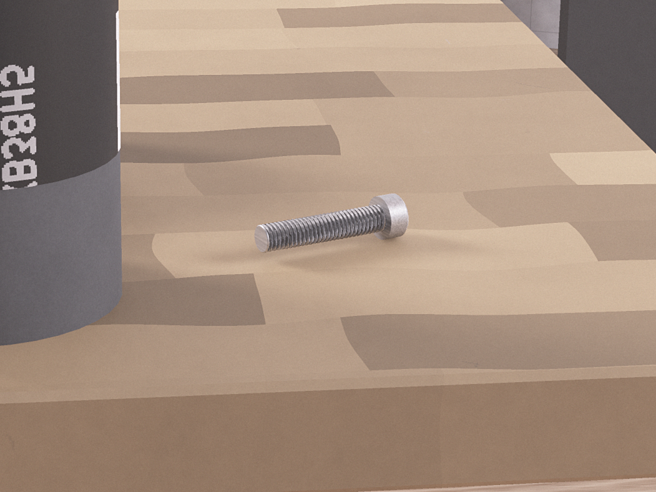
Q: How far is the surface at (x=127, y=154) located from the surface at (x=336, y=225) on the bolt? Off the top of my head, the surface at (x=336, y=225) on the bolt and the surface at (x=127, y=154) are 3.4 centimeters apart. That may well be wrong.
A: Estimated: 11.1 centimeters.
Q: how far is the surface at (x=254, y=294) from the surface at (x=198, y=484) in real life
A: My estimate is 6.8 centimeters.
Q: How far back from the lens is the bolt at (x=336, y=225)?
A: Roughly 59.1 centimeters.
